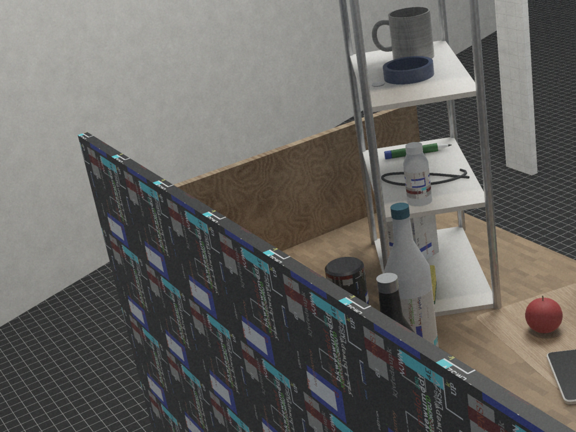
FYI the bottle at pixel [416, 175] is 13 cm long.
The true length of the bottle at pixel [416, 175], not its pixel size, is 13 cm.
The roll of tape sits 199 cm from the camera.
